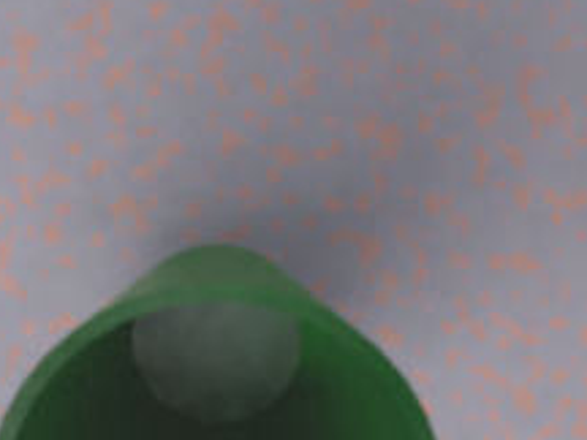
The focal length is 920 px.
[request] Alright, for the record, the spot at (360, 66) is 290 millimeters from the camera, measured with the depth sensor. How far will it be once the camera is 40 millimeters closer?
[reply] 250 millimeters
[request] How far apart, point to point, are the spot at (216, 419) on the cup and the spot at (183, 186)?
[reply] 75 millimeters
